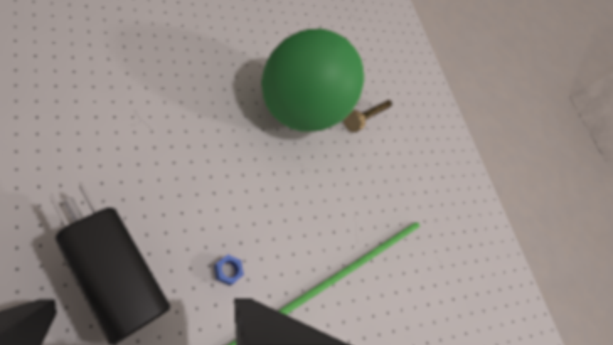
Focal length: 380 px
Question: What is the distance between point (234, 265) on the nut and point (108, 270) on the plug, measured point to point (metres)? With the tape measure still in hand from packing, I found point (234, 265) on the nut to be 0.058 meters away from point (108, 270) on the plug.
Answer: 0.058 meters

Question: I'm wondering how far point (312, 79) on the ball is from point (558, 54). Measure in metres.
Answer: 2.167 meters

